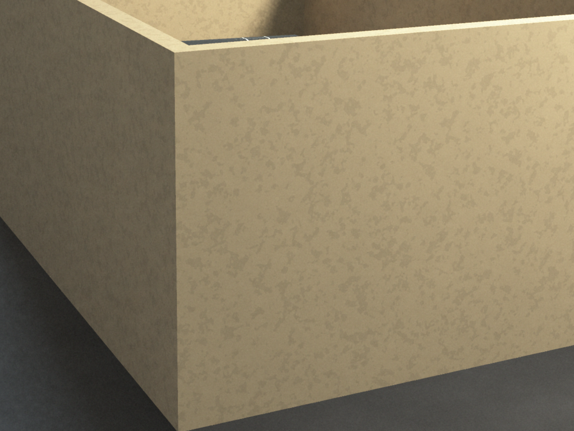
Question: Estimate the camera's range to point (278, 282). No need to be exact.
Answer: 0.56 meters

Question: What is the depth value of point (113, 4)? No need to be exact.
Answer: 0.87 meters

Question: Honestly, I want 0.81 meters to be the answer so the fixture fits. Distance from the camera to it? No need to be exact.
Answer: 0.87 meters

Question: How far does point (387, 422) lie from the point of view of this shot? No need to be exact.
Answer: 0.57 meters

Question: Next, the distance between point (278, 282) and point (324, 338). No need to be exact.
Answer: 0.04 meters

